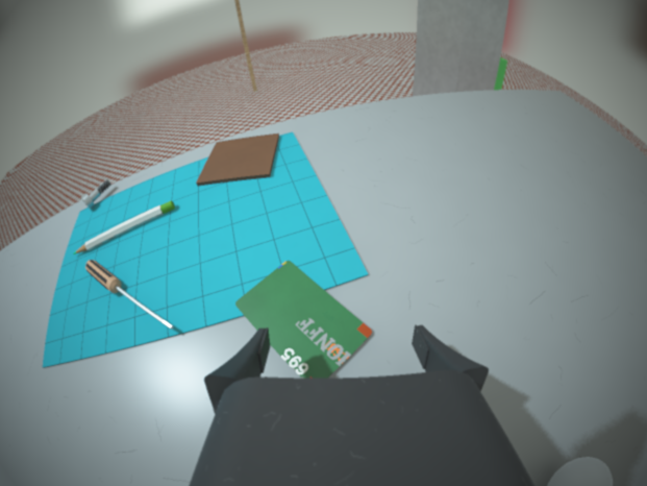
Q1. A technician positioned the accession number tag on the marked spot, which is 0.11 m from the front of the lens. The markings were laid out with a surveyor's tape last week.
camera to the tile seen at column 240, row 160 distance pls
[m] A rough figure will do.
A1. 0.31

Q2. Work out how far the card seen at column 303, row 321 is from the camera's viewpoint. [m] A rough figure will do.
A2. 0.19

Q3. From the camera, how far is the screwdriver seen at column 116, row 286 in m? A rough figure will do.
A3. 0.21

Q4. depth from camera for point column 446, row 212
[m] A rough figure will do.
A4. 0.24

